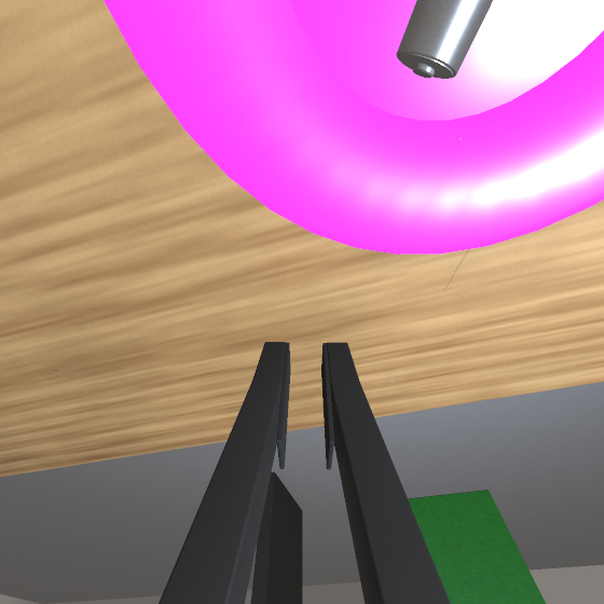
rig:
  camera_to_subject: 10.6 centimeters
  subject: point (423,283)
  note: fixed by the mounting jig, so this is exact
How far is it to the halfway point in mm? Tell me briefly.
It works out to 53 mm.

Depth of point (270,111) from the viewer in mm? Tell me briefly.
Depth: 66 mm.

